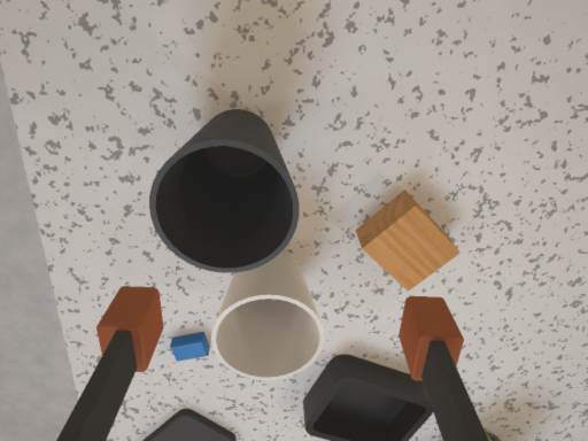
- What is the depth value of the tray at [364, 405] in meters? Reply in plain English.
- About 0.42 m from the camera.
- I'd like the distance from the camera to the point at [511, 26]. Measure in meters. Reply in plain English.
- The point at [511, 26] sits about 0.27 m away.
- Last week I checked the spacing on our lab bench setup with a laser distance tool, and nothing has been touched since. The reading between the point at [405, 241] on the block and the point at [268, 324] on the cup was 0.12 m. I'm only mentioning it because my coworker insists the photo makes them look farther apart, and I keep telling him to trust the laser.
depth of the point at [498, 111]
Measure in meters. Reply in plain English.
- It's 0.29 m away.
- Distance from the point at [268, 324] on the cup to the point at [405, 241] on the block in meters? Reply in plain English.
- Straight line: 0.12 m.
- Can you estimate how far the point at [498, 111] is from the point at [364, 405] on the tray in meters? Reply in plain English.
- 0.29 m
